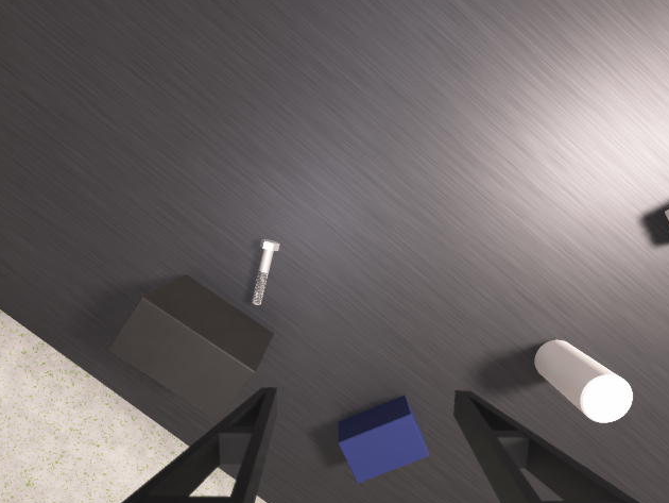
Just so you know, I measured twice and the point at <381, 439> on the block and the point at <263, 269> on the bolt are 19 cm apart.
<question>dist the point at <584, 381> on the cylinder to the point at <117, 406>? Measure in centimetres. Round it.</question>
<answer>183</answer>
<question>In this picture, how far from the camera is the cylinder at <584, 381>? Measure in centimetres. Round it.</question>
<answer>30</answer>
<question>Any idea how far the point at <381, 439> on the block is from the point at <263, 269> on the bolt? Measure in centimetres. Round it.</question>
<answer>19</answer>
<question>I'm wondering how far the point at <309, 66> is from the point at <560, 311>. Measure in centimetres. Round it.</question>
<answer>32</answer>
